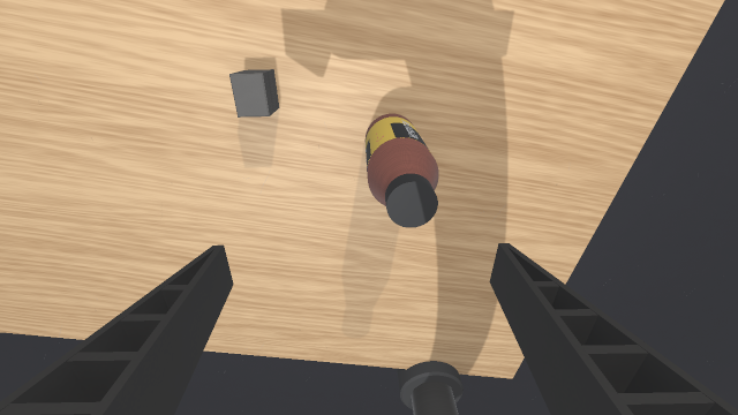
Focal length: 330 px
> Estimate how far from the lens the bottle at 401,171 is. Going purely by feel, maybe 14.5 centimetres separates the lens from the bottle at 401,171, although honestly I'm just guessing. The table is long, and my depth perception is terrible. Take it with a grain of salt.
20.1 centimetres.
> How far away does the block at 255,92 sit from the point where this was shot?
25.6 centimetres.
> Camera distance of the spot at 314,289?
39.7 centimetres.
